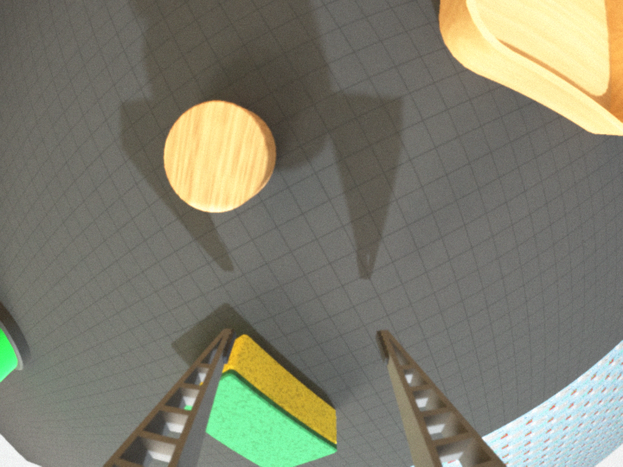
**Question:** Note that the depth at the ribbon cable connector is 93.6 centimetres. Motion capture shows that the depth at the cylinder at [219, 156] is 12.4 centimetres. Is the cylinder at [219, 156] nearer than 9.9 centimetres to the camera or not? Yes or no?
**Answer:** No.

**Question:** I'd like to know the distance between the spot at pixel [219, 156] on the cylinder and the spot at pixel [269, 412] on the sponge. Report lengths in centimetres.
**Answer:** 14.2 centimetres.

